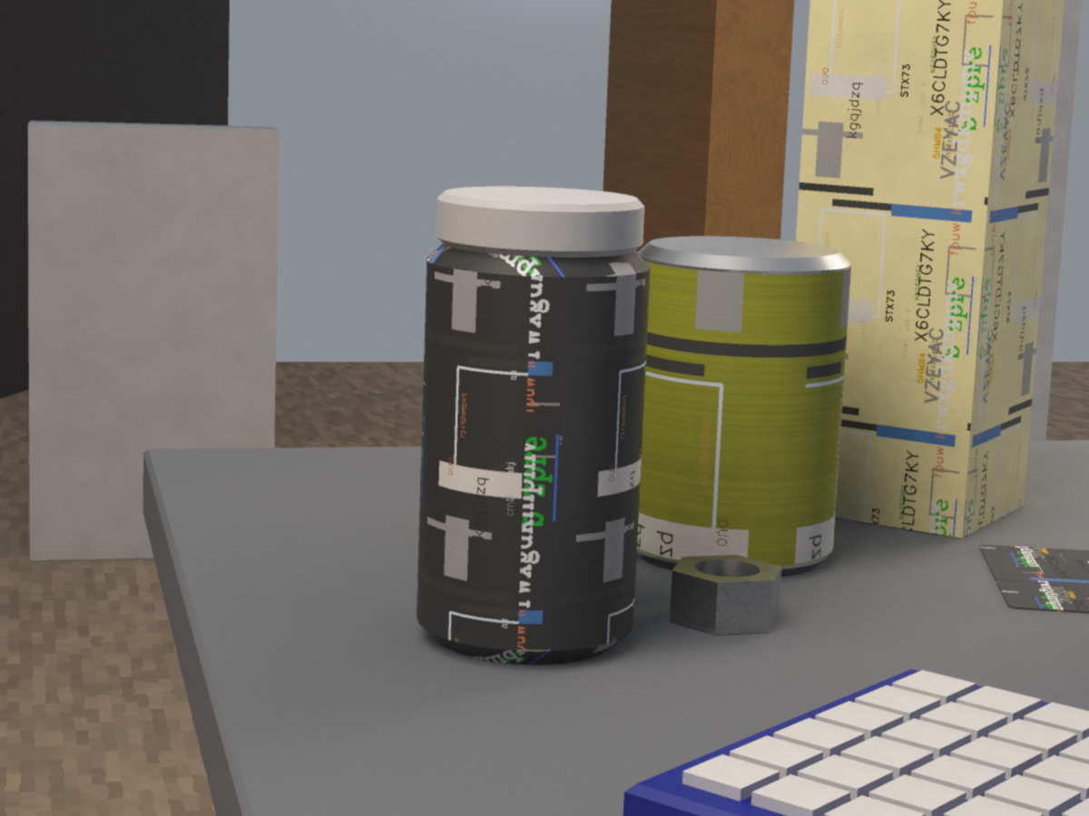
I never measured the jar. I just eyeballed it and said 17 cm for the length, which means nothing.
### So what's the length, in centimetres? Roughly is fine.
Roughly 14 cm.

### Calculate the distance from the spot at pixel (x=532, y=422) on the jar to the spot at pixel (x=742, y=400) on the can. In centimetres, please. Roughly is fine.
Roughly 13 cm.

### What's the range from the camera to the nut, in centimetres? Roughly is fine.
Roughly 67 cm.

